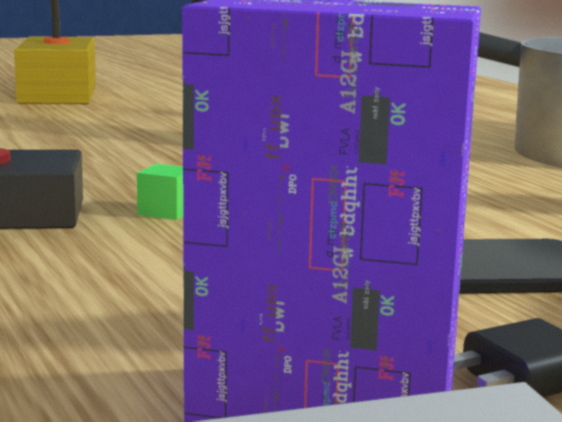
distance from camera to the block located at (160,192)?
~65.9 cm.
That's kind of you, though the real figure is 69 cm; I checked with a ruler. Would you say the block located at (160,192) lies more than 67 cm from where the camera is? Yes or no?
Yes.
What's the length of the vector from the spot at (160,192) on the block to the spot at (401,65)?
~36.9 cm.
